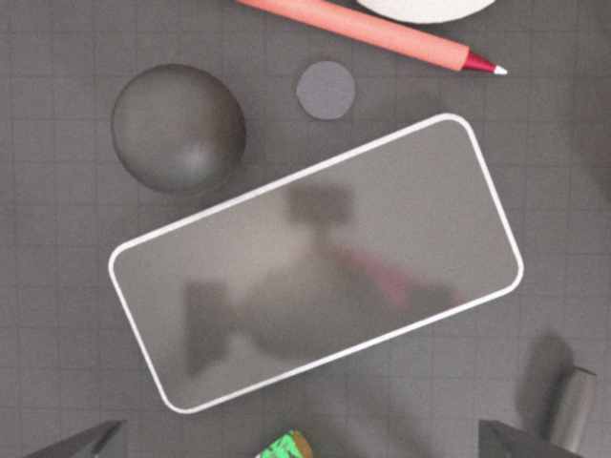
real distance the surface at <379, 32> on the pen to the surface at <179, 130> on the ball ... 80 millimetres
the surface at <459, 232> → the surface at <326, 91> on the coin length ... 71 millimetres
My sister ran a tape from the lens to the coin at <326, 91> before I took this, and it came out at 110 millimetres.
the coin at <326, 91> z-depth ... 110 millimetres
